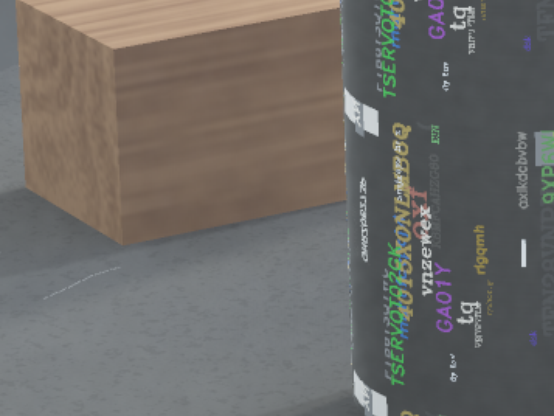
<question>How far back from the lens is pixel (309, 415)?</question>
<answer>37.4 inches</answer>
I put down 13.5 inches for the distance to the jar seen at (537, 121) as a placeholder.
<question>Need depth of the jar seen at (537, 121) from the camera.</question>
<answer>34.9 inches</answer>
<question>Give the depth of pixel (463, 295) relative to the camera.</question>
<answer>35.5 inches</answer>
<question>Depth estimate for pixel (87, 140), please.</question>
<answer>41.7 inches</answer>
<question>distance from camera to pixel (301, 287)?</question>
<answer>40.2 inches</answer>
